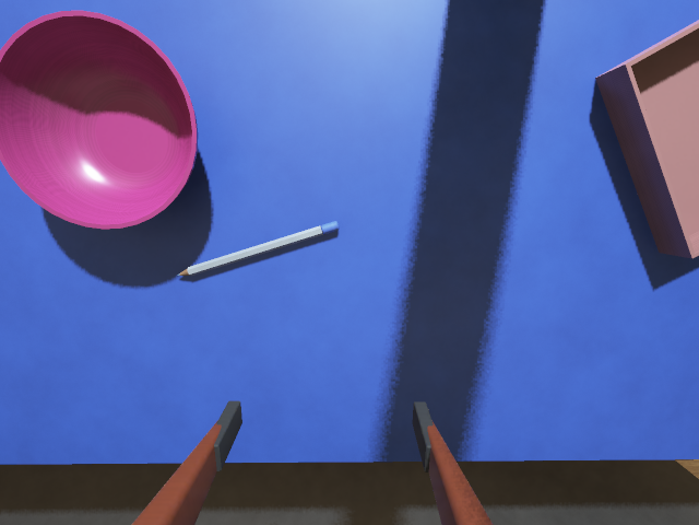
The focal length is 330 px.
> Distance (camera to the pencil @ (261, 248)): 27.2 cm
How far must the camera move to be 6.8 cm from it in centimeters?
20.4 cm
